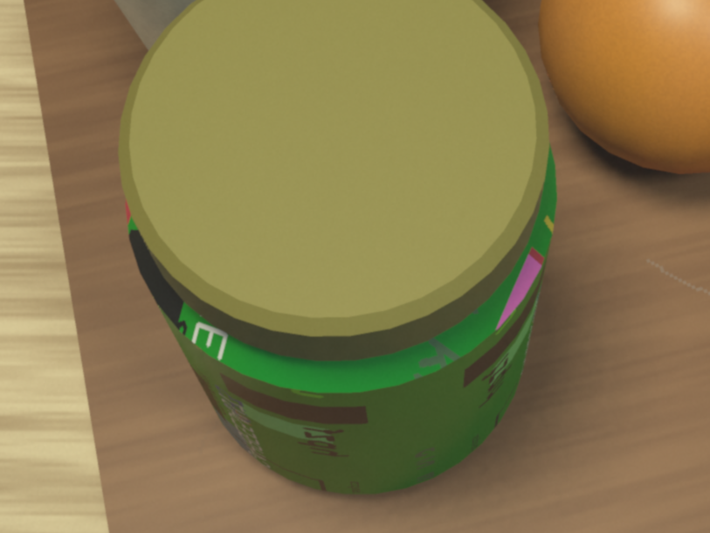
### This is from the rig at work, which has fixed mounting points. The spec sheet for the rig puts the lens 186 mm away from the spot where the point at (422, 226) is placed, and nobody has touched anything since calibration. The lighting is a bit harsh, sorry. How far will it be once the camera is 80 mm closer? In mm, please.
106 mm

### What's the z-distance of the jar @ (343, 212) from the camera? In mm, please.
187 mm

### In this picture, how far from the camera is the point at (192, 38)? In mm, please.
199 mm

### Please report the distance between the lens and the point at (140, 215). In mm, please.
190 mm

